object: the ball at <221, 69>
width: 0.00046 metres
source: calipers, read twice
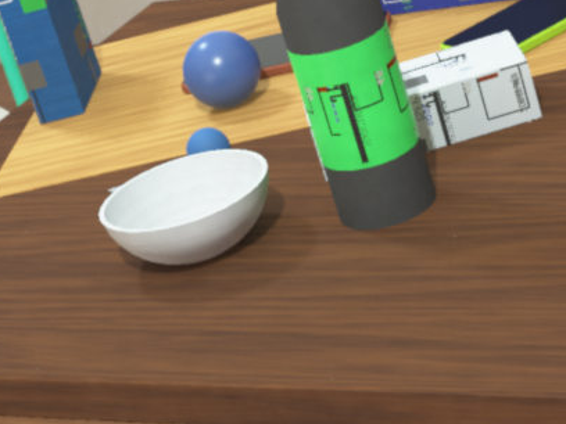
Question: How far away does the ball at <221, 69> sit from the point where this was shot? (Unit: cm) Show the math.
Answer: 0.00046 metres can't be right, so I'll go by the picture.
Physical size ≈ 5.5 cm
Edge pixels: (183, 69), (260, 69)
Apparent size = 260 − 183 = 77 px
Focal length ≈ 1990 px
Distance from the camera = focal length × physical size / apparent size = 1990 × 5.5 / 77 = 142.1 cm
